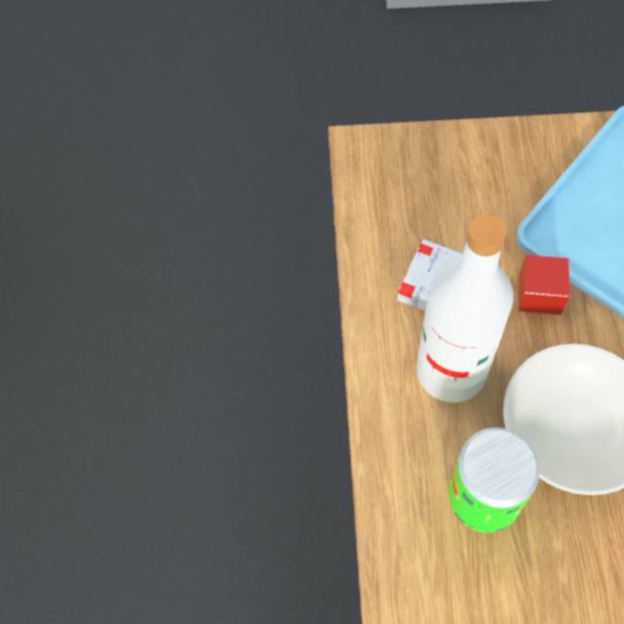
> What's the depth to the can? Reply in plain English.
The z-distance from the camera to the can is 88.3 cm.
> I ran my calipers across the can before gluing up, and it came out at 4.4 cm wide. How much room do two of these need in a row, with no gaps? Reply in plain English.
Going by the figure you gave, it's 8.8 cm.
